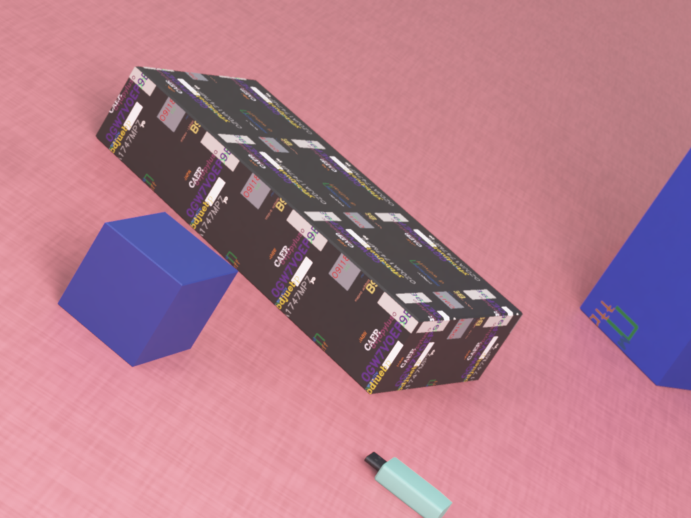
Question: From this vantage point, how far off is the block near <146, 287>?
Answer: Depth: 658 mm.

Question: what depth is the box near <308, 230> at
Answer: I'd estimate 765 mm.

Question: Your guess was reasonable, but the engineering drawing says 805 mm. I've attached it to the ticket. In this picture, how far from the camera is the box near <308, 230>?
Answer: The depth is 805 mm.

